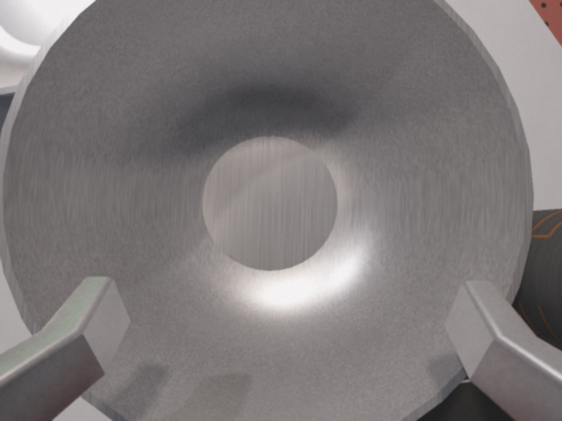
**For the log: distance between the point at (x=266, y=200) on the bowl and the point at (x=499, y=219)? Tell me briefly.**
Somewhere around 108 millimeters.

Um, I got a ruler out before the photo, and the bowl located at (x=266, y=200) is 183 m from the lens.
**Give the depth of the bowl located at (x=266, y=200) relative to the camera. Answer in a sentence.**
It looks closer to 183 millimeters, so I'd double-check that 183 m.

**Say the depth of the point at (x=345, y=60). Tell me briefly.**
Close to 160 millimeters.

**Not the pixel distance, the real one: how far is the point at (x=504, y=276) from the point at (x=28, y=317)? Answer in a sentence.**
They're about 163 millimeters apart.

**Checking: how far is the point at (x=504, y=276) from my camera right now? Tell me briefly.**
Maybe 119 millimeters.

